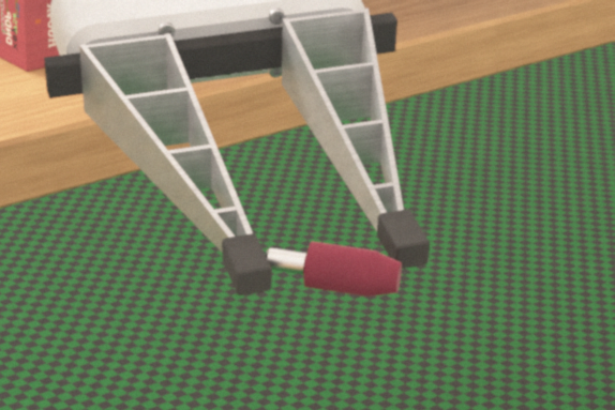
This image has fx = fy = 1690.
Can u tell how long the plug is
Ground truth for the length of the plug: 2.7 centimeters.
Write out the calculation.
Physical size = 2.7 cm, as given
So the length is 2.7 cm.
